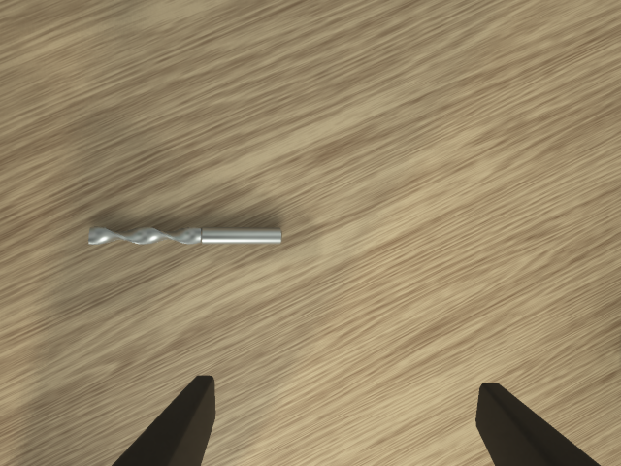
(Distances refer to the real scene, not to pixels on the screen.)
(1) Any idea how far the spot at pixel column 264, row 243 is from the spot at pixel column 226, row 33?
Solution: 9.5 centimetres
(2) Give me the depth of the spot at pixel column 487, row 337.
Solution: 27.4 centimetres
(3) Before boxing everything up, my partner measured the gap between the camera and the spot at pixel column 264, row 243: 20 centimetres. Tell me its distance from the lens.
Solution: 20 centimetres
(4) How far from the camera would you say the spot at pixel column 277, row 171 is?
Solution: 19.7 centimetres
